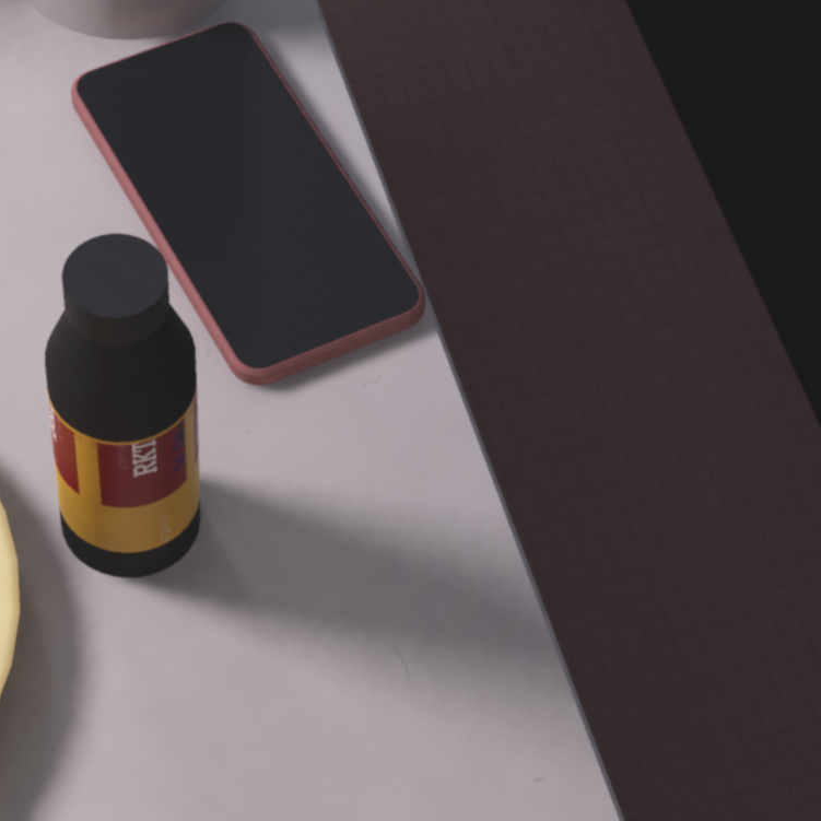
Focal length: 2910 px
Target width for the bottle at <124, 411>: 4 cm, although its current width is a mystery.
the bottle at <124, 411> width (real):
4.3 cm
